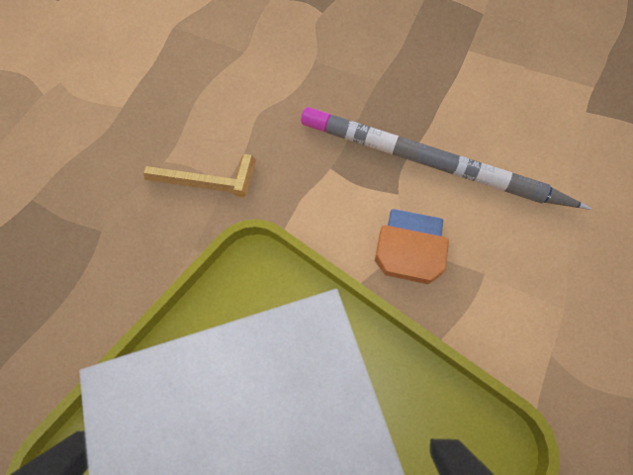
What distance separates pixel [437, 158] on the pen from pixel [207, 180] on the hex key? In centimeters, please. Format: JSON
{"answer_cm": 11}

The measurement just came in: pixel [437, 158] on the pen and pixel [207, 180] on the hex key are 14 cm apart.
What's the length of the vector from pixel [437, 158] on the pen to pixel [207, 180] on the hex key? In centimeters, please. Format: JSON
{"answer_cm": 14}

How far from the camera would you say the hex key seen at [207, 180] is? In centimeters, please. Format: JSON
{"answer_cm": 26}

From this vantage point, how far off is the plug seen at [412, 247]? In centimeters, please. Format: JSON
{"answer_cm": 23}

